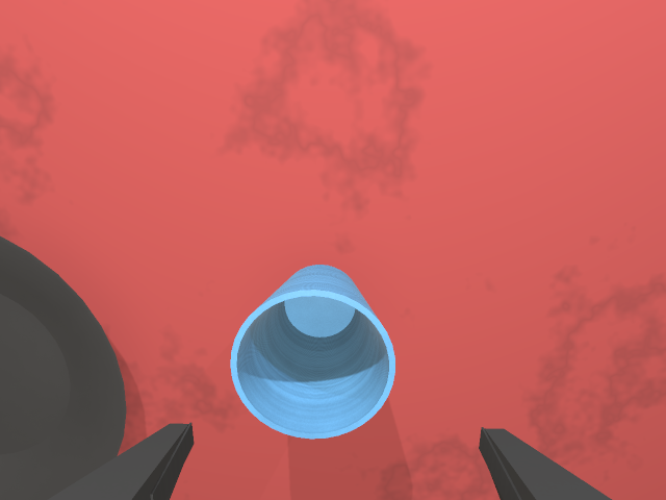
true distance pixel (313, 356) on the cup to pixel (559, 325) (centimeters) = 17
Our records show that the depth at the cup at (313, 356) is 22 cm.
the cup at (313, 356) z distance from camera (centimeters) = 22
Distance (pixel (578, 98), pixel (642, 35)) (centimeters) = 4
